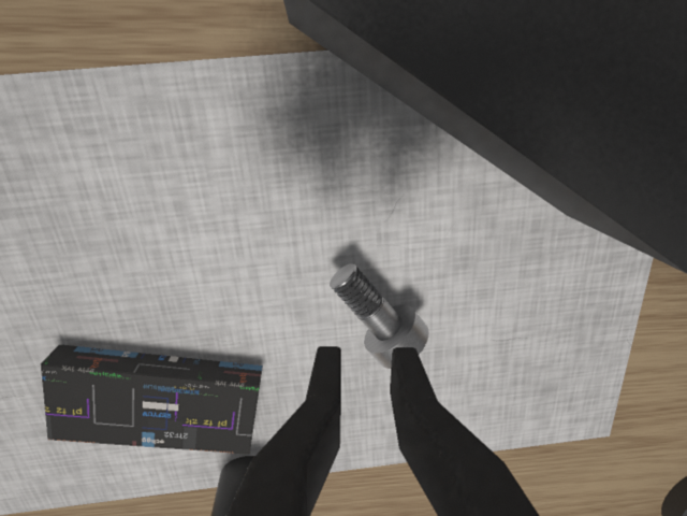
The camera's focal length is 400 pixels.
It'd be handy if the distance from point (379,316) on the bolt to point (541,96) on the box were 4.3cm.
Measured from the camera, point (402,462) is 32cm away.
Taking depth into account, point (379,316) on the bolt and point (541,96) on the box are 13.9cm apart.
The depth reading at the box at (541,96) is 13.5cm.
